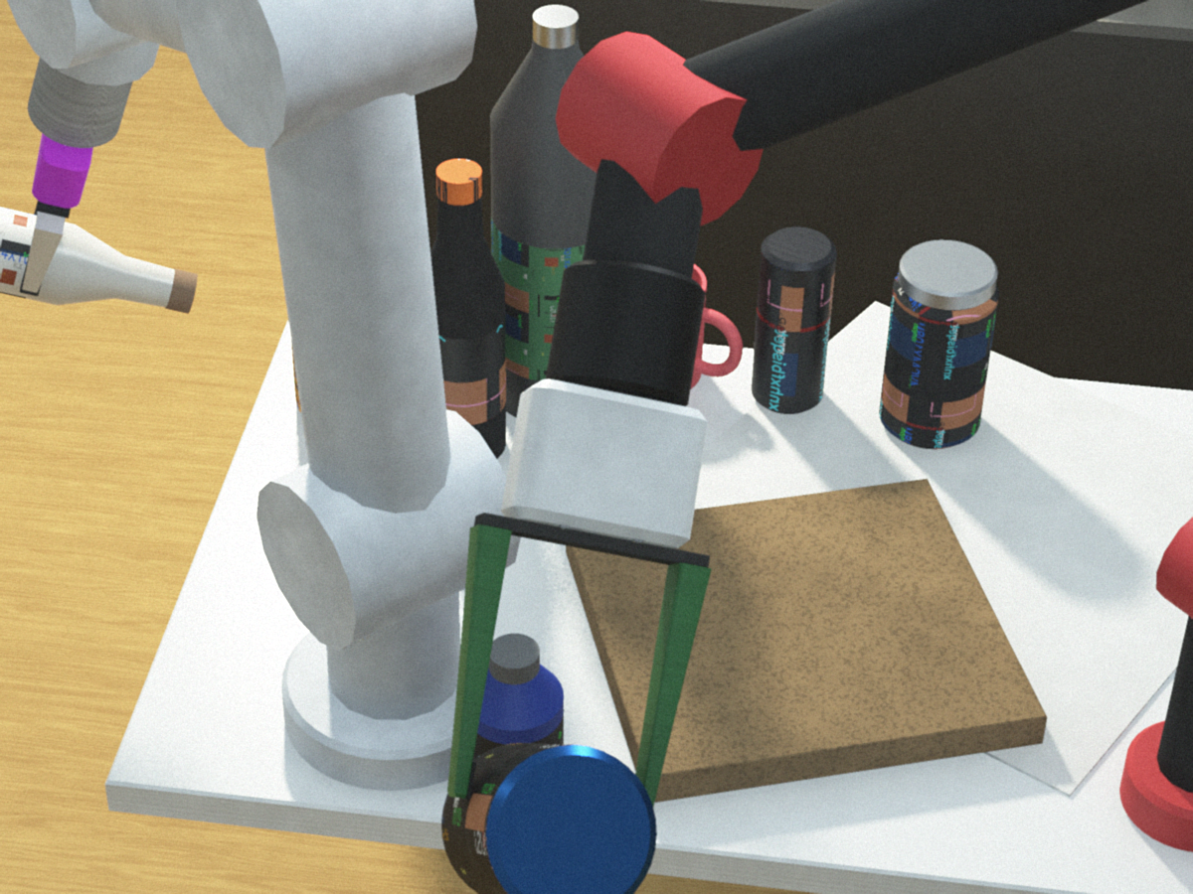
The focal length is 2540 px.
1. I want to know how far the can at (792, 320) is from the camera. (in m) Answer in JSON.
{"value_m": 1.79}
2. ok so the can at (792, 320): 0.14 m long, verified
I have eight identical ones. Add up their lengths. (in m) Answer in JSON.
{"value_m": 1.12}
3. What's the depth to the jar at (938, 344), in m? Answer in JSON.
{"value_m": 1.76}
